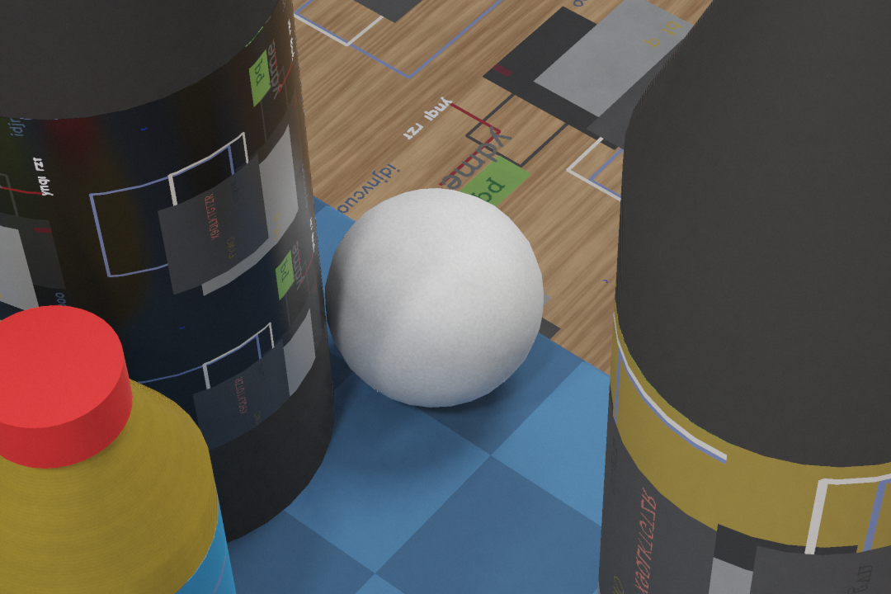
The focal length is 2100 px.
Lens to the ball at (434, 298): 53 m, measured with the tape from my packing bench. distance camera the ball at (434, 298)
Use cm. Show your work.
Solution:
53 m can't be right, so I'll go by the picture.
Real size ≈ 5.5 cm
Opposite edges: (357, 374), (511, 221)
Size in pixels = √((511 − 357)² + (374 − 221)²) = 217 px
Distance from the camera = focal length × real size ÷ size in pixels = 2100 × 5.5 ÷ 217 = 53.2 cm
